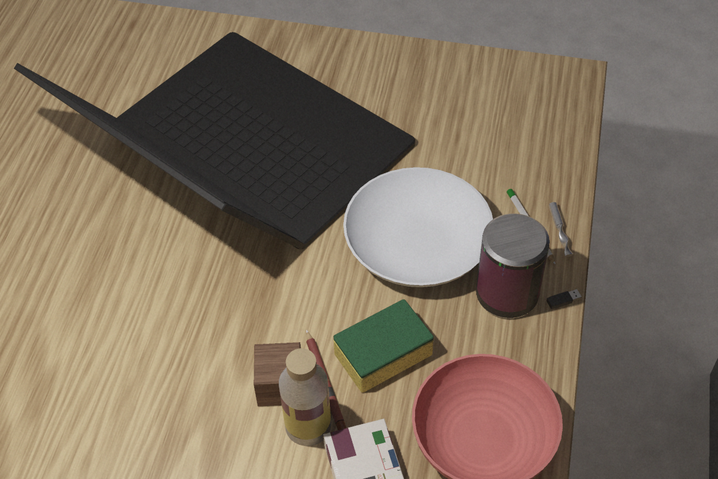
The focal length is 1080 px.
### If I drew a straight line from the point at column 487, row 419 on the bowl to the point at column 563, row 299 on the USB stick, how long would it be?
Approx. 184 mm.

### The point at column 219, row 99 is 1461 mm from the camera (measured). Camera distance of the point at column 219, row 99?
1461 mm.

